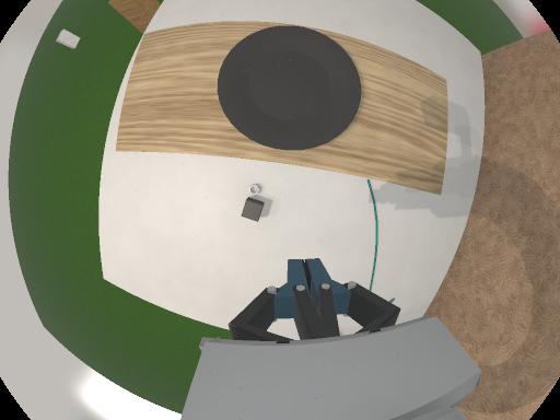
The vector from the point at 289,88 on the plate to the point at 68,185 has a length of 223.7 cm.
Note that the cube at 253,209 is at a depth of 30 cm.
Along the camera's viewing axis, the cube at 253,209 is 30 cm out.
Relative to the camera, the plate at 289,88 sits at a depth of 28.2 cm.
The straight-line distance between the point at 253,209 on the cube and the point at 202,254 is 13.5 cm.
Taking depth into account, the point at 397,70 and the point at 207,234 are 47 cm apart.
